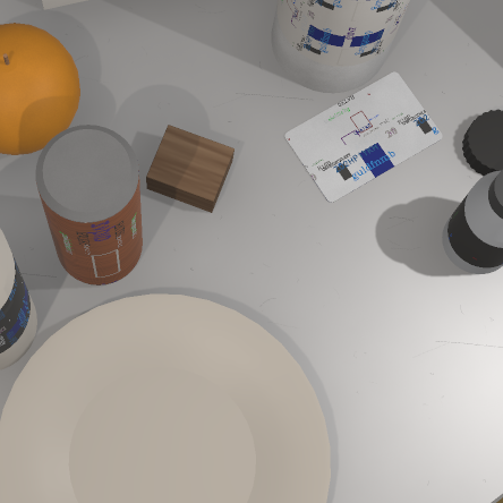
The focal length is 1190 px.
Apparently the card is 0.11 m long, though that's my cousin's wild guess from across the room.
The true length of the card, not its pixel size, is 0.086 m.
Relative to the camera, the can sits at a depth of 0.598 m.
